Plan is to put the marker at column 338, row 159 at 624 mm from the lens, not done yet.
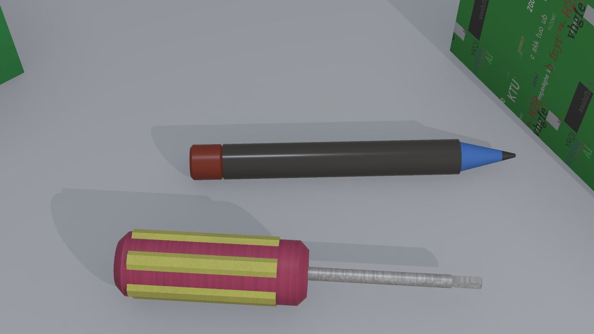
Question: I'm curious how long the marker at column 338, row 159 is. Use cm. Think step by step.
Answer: Distance from the camera ~ 33.9 cm
Edge pixels: (189, 162), (515, 155)
Size in pixels = sqrt((515 - 189)**2 + (162 - 155)**2) = 326 px
Focal length ~ 920 px
Real size = distance from the camera * size in pixels / focal length = 33.9 * 326 / 920 = 12.0 cm
